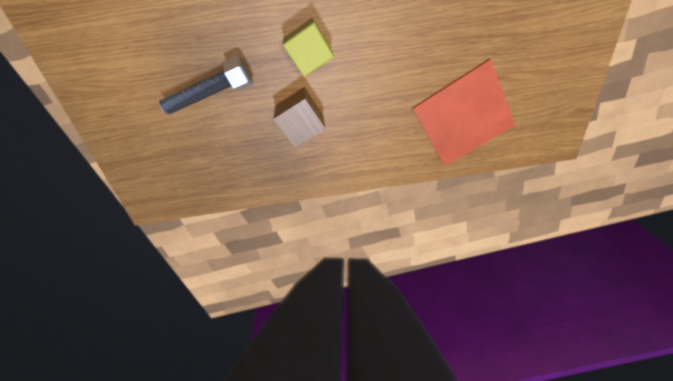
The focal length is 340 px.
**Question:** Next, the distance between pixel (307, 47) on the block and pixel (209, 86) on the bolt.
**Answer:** 9.7 cm

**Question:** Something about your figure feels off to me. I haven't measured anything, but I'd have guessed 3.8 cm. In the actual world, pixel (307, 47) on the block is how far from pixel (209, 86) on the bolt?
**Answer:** 9.7 cm

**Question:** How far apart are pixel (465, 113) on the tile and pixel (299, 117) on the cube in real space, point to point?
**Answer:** 18 cm

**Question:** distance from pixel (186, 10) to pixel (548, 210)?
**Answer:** 48.9 cm

